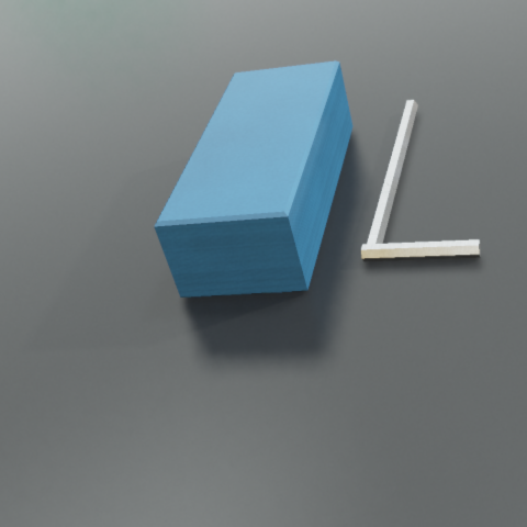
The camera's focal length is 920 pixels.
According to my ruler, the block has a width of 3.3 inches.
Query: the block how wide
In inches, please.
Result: 3.3 inches
